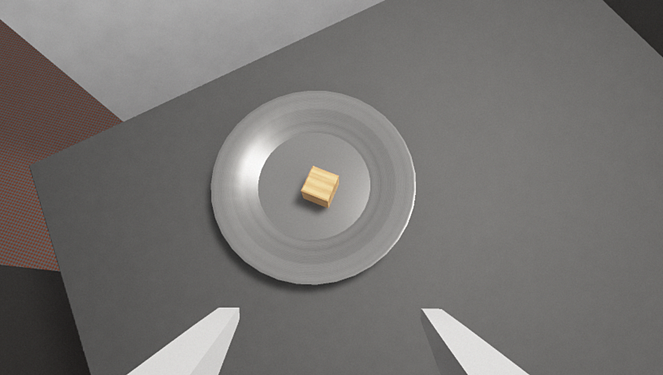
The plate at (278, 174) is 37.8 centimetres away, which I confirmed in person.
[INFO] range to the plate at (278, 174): 37.8 centimetres.
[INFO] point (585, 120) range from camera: 39.4 centimetres.
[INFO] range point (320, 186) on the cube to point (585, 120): 31.2 centimetres.
